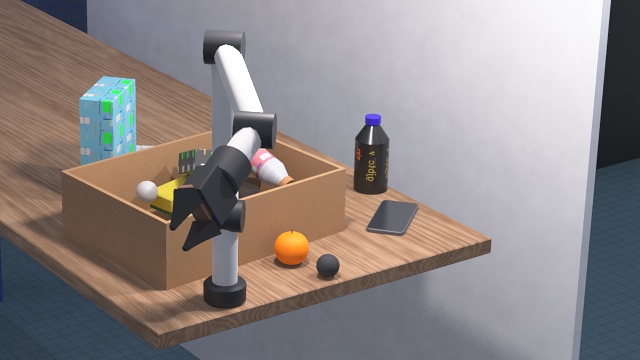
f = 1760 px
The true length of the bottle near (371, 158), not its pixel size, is 0.15 m.
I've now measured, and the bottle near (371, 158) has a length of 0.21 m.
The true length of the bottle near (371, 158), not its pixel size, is 0.21 m.
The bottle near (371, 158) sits 4.51 m from the camera.
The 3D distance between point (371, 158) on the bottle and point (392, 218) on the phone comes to 0.21 m.
